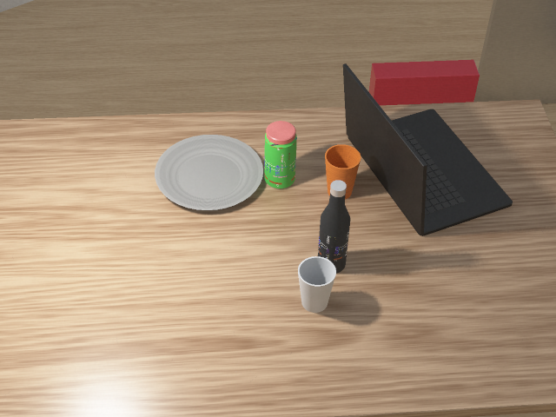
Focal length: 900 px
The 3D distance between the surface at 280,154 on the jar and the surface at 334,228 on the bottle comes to 0.27 m.
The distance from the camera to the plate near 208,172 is 2.07 m.
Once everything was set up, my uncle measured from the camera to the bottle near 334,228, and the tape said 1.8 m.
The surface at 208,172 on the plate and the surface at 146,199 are 0.16 m apart.
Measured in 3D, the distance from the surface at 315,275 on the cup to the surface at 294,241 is 0.15 m.
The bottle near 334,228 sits 1.8 m from the camera.
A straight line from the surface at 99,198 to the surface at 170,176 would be 0.17 m long.
